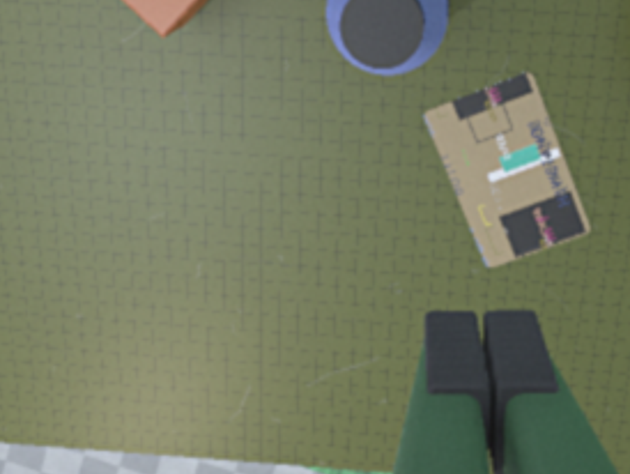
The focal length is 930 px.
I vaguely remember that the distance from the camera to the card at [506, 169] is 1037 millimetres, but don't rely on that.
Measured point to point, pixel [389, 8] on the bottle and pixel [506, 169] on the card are 142 millimetres apart.
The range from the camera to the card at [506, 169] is 436 millimetres.
